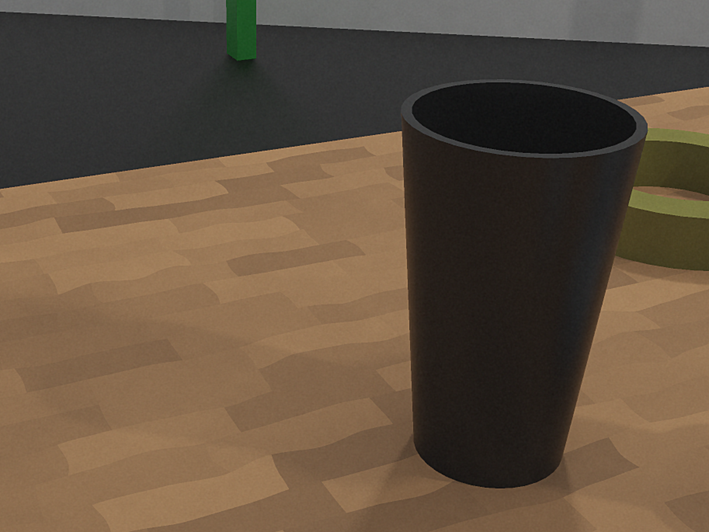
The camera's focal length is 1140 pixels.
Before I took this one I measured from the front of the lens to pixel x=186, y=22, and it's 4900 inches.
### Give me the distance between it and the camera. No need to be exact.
That 4900 inches doesn't fit this picture. I'd estimate 147 inches.

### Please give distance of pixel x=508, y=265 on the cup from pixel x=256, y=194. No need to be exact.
Straight line: 10 inches.

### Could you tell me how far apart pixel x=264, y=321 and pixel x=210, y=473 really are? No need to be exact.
Roughly 4 inches in a straight line.

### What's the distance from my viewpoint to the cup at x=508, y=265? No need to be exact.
The cup at x=508, y=265 sits about 12 inches away.

